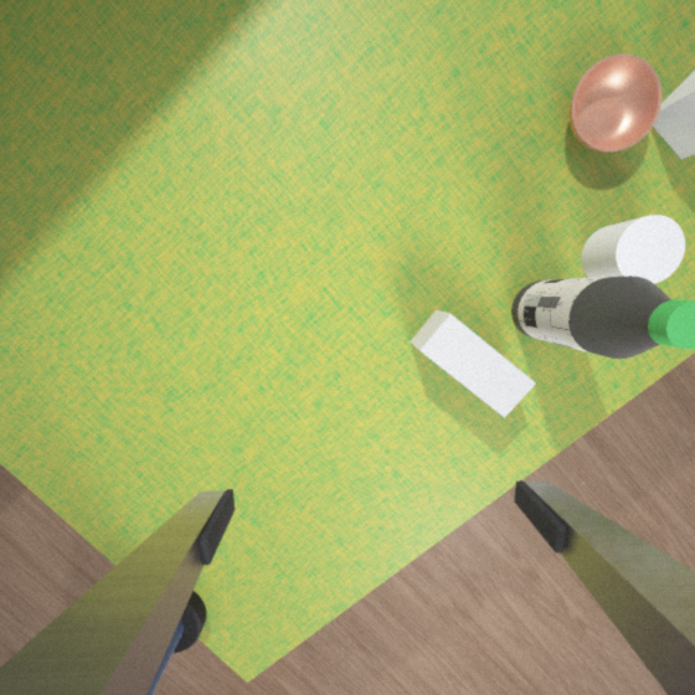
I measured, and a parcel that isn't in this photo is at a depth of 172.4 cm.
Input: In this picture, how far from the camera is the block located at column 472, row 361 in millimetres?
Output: The block located at column 472, row 361 sits about 322 mm away.
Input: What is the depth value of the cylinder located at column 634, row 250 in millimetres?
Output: The cylinder located at column 634, row 250 sits about 308 mm away.
